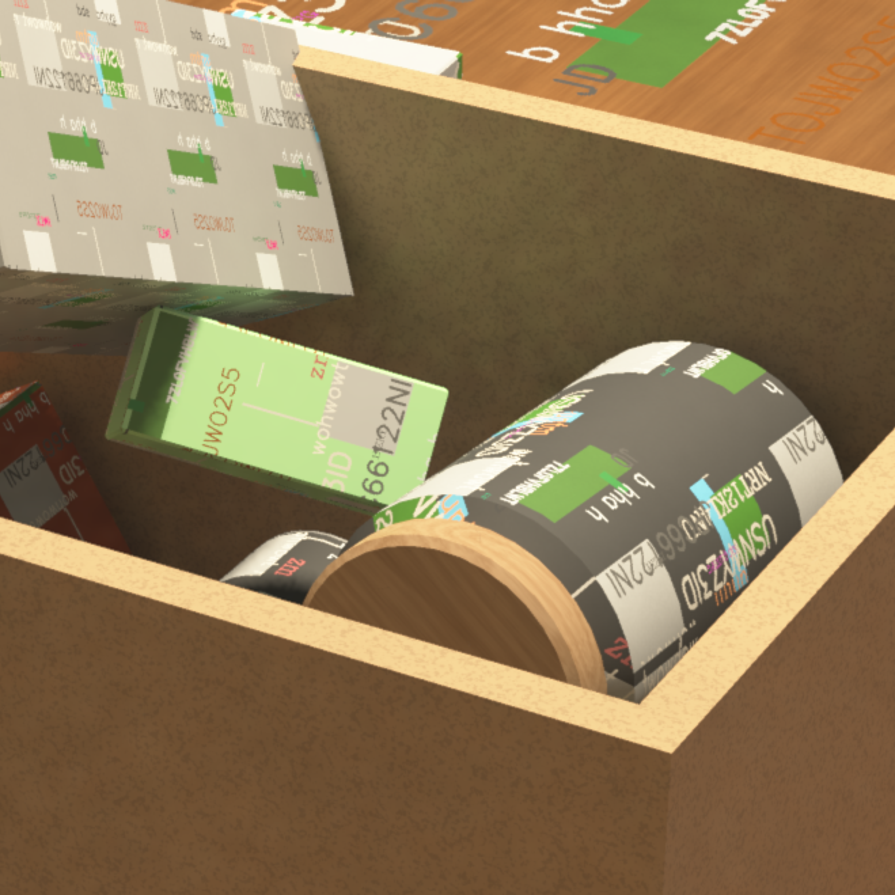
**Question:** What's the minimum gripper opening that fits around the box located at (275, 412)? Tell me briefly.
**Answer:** Close to 34 mm.

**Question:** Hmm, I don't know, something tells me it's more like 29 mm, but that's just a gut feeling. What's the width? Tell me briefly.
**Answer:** My estimate is 34 mm.

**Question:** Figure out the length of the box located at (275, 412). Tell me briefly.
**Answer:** around 76 mm

